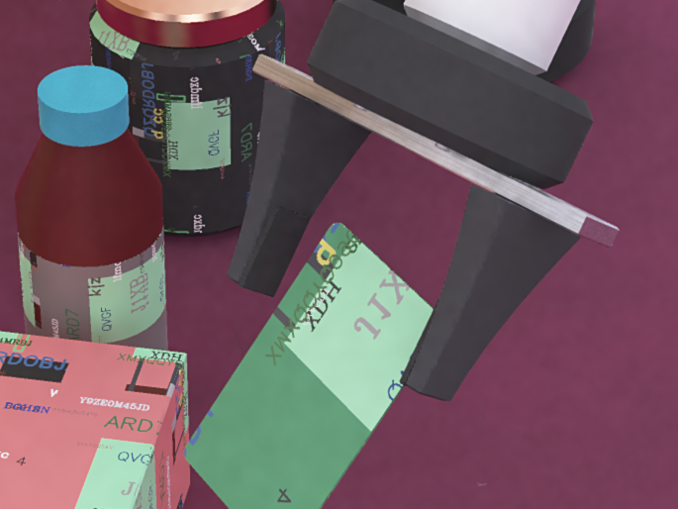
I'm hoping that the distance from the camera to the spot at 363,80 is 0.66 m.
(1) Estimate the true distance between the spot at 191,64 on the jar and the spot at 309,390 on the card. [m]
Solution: 0.247
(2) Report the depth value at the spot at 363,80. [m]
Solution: 0.61
